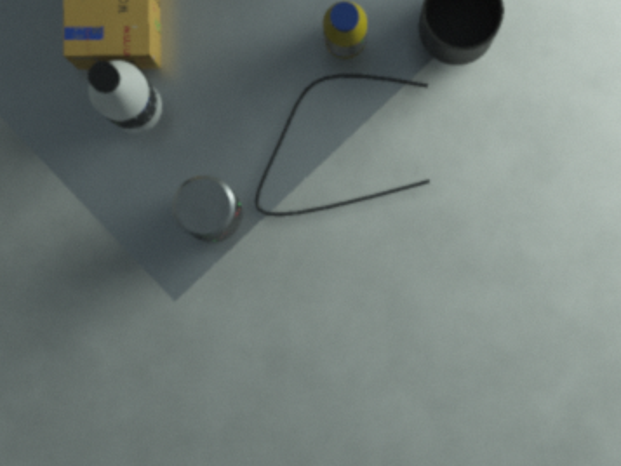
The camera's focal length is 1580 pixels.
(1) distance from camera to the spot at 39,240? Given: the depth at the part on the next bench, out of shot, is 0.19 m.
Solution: 1.79 m, roughly.
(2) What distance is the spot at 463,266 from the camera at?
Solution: 1.77 m or so.
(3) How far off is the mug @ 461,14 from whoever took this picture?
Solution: Looks like 1.78 m.
